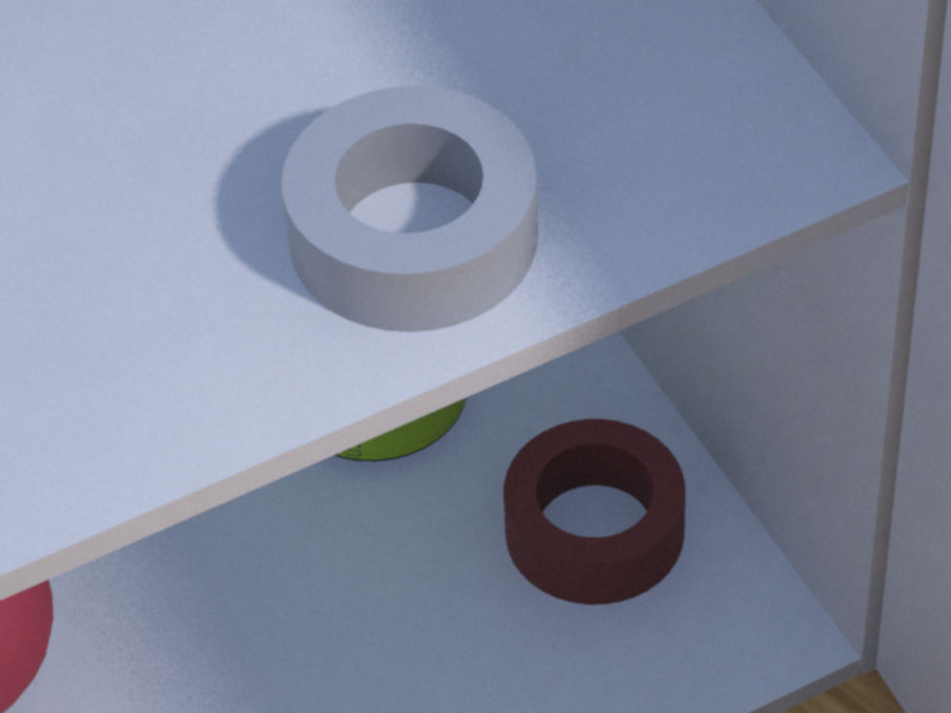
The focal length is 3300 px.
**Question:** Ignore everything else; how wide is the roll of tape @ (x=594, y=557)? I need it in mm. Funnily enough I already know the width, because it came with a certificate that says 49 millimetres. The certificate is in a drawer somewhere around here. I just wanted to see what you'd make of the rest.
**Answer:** 49 millimetres

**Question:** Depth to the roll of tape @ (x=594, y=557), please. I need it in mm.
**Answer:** 887 millimetres

